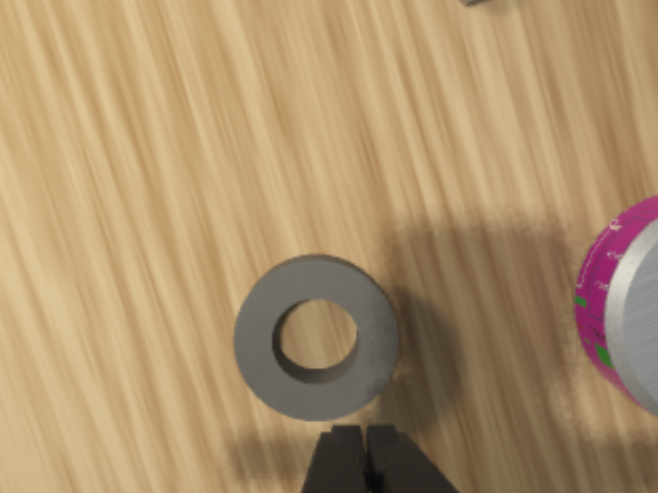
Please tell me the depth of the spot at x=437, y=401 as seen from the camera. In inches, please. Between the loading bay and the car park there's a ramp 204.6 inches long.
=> roughly 9.9 inches
